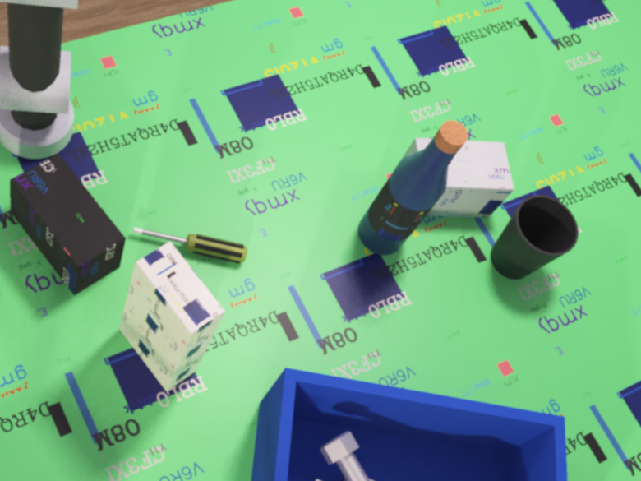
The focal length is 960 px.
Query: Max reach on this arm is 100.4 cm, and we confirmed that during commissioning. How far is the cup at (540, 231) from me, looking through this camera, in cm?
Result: 121 cm
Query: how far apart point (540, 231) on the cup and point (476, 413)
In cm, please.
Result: 30.9 cm
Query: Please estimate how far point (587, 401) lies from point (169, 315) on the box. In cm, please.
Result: 54.7 cm
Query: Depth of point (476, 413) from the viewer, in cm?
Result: 99.1 cm
